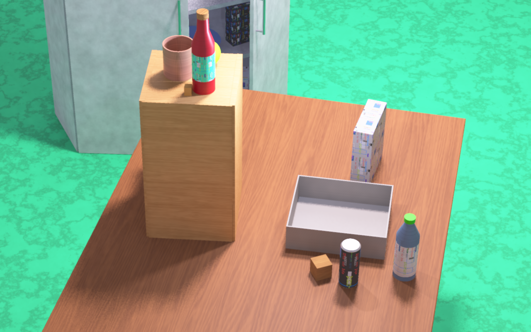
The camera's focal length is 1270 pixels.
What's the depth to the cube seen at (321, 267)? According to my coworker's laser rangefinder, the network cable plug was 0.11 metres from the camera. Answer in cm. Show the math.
Physical span ≈ 6.3 cm
Opposite edges: (310, 270), (332, 264)
Apparent span = sqrt((332 - 310)^2 + (270 - 264)^2) = 23 px
Distance from the camera = focal length * physical span / apparent span = 1270 * 6.3 / 23 = 347.9 cm
